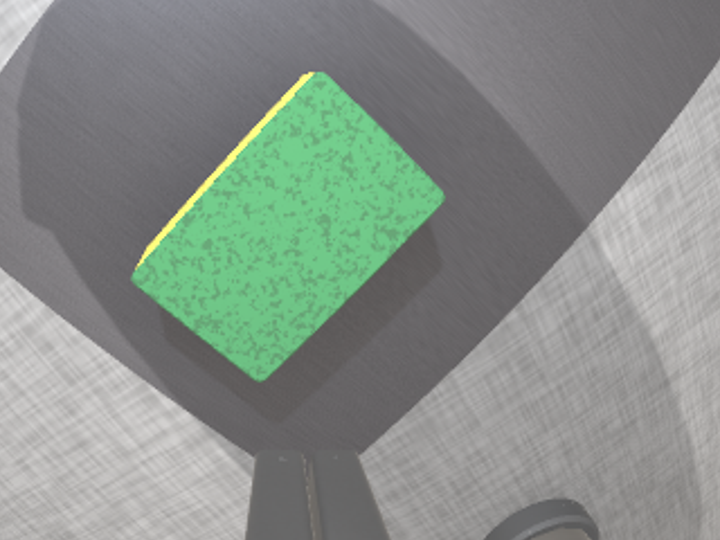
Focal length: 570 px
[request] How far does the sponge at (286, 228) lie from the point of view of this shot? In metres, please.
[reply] approximately 0.213m
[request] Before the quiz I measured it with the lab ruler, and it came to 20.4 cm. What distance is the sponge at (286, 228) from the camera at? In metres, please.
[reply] 0.204m
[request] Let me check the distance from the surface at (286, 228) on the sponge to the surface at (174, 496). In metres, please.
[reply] approximately 0.169m
